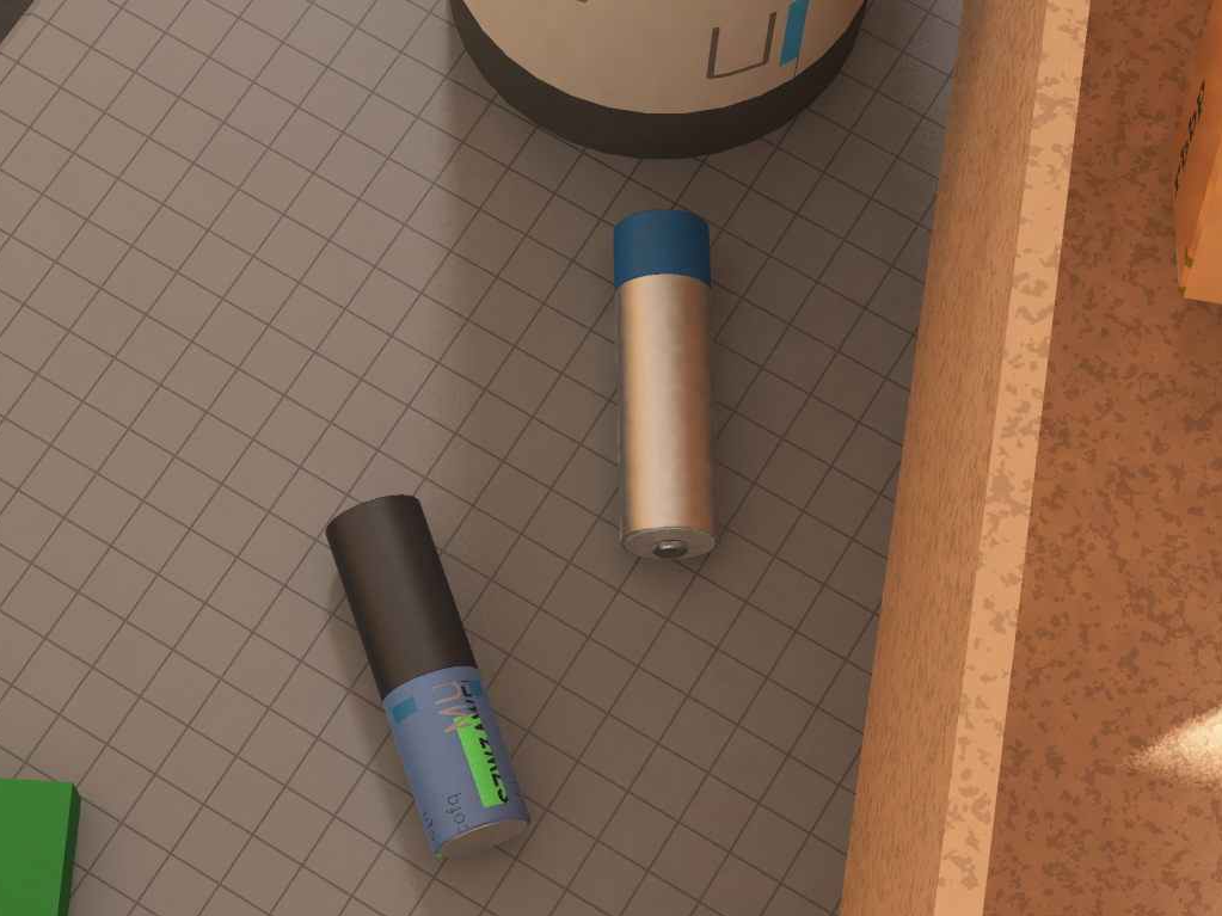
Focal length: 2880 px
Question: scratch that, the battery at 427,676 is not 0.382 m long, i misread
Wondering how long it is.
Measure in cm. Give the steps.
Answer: Distance ≈ 40.2 cm
Edge pixels: (368, 500), (486, 849)
Size in pixels = √((486 - 368)² + (849 - 500)²) = 368 px
Real size = distance × size in pixels / focal length = 40.2 × 368 / 2880 = 5.1 cm
